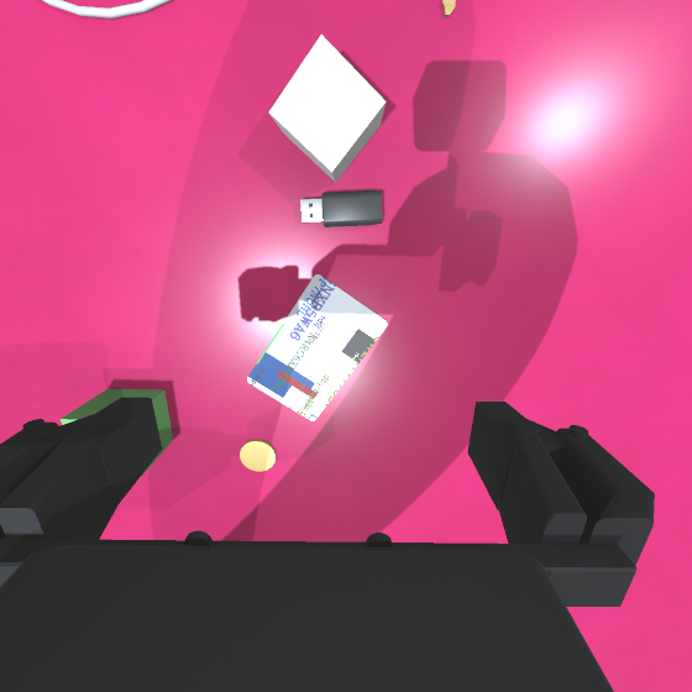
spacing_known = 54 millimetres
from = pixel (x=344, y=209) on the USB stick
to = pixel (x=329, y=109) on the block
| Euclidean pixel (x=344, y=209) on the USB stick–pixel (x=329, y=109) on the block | 54 millimetres |
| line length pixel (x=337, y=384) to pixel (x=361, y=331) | 45 millimetres |
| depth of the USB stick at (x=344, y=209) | 211 millimetres |
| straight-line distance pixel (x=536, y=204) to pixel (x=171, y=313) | 257 millimetres |
